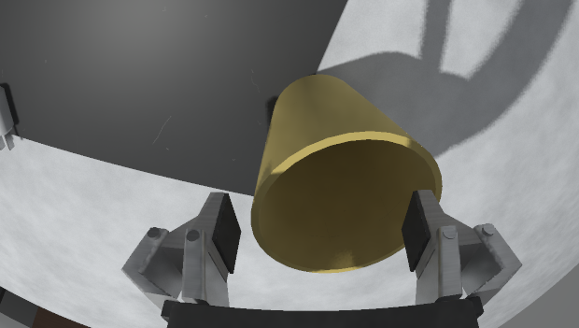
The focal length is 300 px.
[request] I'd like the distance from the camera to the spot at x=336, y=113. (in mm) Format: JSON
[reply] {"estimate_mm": 105}
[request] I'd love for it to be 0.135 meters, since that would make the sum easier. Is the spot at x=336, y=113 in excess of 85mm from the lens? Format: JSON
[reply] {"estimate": true}
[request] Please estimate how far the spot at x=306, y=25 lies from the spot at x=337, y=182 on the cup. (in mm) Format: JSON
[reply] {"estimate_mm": 91}
